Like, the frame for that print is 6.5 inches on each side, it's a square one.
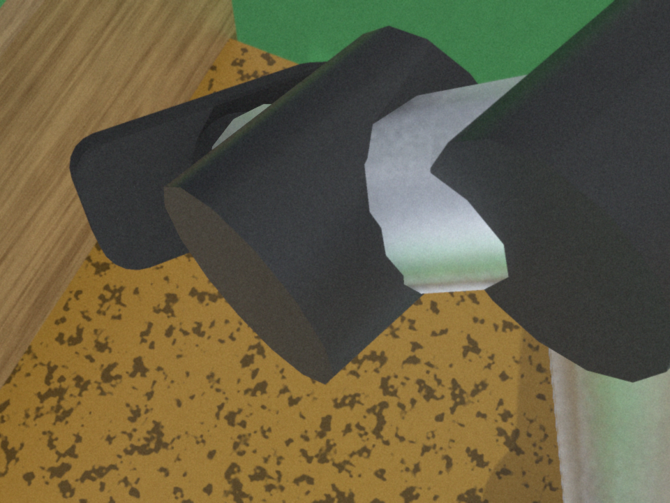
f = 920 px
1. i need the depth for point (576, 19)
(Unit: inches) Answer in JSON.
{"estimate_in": 77.9}
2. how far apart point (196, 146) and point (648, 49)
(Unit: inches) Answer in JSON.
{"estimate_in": 8.5}
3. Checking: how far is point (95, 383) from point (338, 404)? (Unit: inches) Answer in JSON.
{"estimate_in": 7}
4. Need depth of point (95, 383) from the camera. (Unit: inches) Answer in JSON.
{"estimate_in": 26.3}
